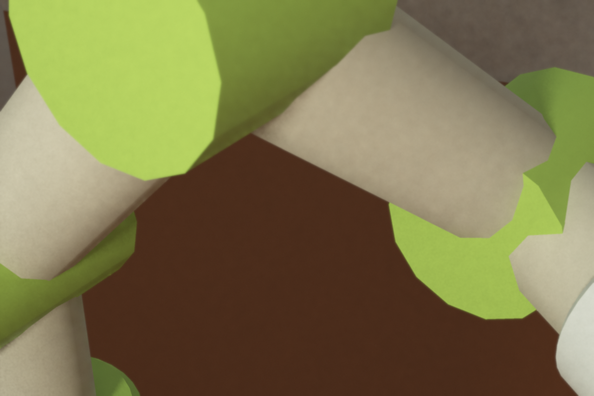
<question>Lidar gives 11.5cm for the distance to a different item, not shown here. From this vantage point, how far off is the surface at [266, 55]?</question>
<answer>25.2cm</answer>
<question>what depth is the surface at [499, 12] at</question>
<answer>259.9cm</answer>
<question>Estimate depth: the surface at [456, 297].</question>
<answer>40.6cm</answer>
